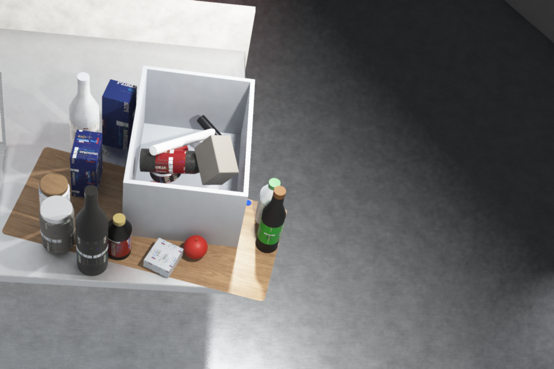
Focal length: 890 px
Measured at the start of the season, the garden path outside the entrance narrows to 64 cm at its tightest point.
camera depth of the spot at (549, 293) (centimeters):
326
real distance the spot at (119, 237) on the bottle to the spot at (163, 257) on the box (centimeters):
13
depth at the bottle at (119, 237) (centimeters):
217
